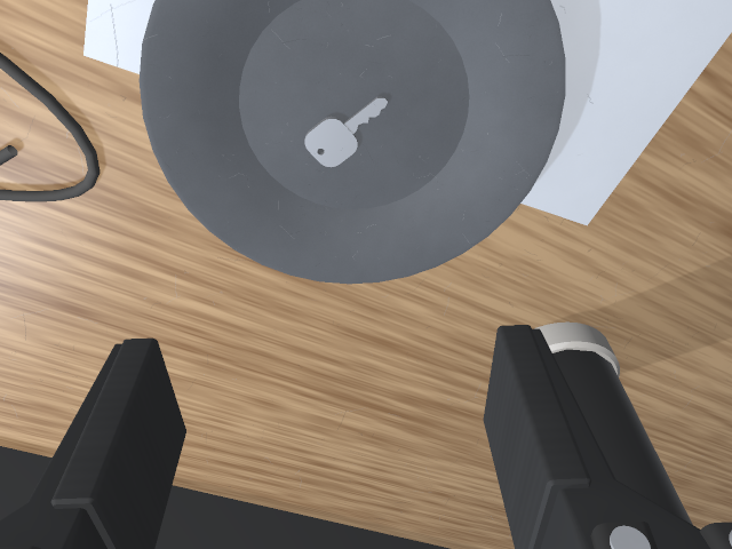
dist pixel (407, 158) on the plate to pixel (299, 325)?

Approximately 6.1 in.

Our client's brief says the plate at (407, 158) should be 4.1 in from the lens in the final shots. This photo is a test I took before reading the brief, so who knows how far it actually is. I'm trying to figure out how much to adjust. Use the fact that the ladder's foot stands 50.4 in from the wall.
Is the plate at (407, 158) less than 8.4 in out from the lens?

no

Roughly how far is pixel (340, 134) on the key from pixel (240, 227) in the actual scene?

Roughly 3.2 in.

